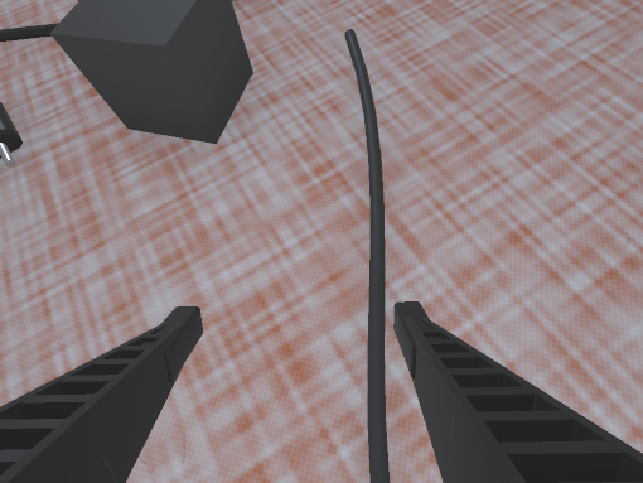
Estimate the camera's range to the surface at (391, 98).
Around 0.197 meters.
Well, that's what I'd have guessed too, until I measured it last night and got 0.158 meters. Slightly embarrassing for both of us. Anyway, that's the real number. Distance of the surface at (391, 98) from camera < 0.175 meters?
Yes
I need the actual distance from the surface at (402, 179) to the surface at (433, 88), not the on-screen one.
It comes to 0.052 meters.
